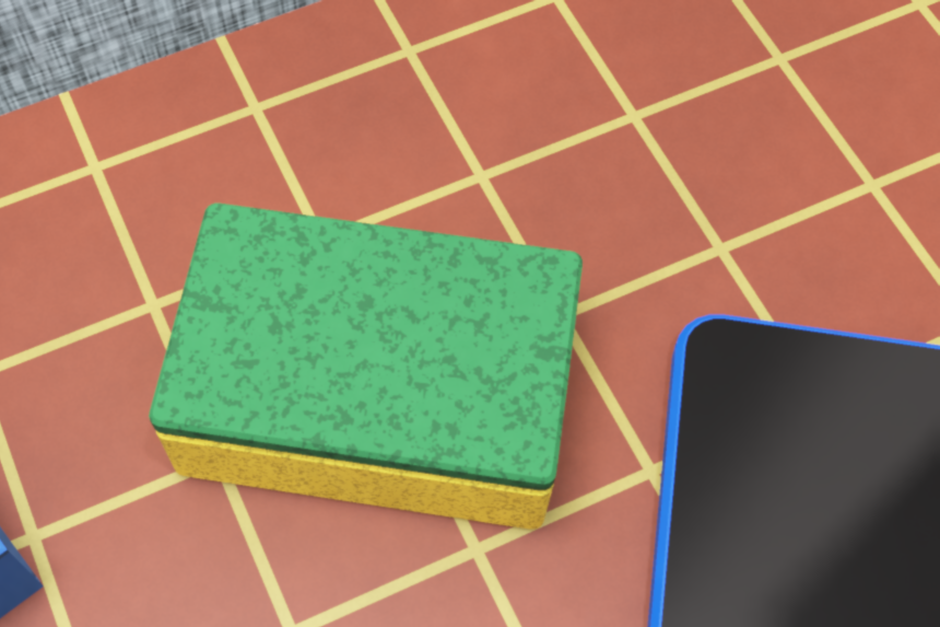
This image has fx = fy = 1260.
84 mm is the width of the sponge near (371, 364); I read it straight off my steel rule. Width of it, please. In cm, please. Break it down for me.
Real size ≈ 8.4 cm (as stated)
Answer: 8.4 cm
